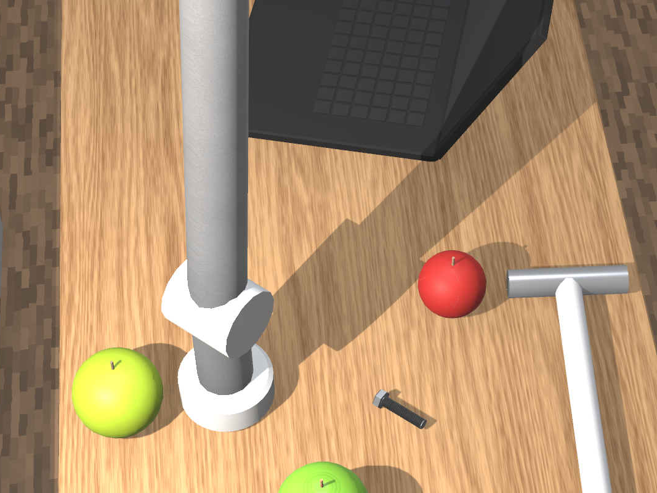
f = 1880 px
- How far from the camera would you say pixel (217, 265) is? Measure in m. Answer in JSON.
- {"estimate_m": 1.51}
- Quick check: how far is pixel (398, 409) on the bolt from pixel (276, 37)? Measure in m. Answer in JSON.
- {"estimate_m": 0.48}
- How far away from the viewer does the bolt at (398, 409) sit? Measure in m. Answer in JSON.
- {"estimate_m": 1.66}
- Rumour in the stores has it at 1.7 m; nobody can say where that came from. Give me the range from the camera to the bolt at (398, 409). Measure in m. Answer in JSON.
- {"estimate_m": 1.66}
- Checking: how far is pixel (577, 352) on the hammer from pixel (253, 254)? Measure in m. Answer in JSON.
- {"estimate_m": 0.33}
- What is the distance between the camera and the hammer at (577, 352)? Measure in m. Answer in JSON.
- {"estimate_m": 1.67}
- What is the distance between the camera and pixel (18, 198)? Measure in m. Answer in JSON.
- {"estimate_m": 2.73}
